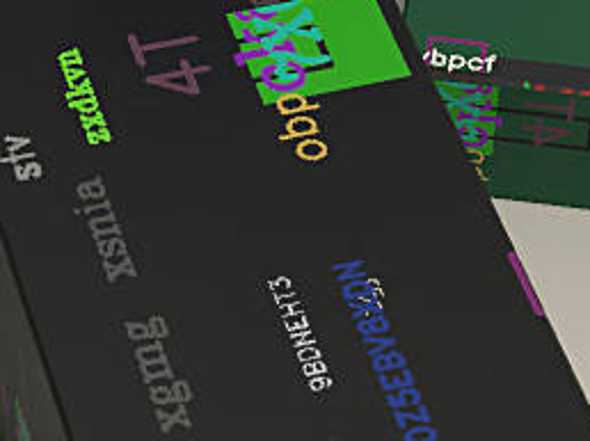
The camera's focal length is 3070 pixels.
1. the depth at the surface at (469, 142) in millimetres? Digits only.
517
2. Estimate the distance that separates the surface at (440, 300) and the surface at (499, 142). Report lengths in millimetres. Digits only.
91
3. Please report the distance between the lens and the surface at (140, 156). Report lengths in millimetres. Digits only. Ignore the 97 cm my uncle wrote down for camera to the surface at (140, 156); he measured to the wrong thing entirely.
447
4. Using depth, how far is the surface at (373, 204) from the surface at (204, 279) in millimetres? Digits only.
28
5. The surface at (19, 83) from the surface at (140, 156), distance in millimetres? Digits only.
24
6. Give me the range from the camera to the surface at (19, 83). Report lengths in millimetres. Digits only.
457
